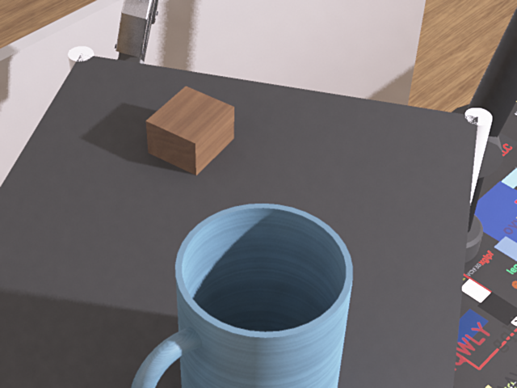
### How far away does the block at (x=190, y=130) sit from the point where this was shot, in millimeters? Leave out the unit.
613

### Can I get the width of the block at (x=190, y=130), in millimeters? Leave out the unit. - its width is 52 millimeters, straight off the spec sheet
52

